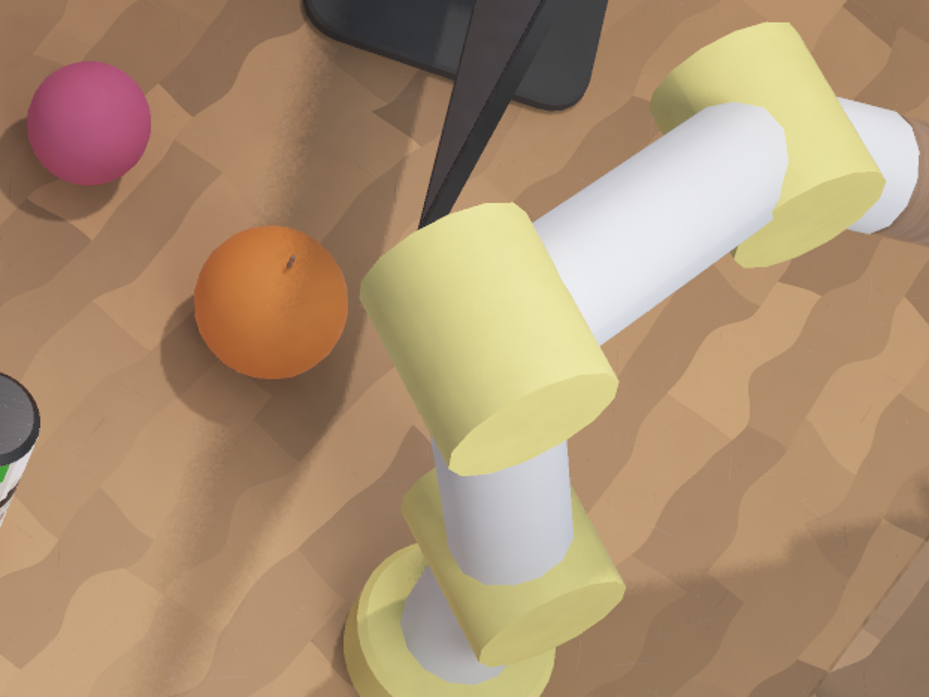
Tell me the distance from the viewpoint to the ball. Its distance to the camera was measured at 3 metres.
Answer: 3 metres
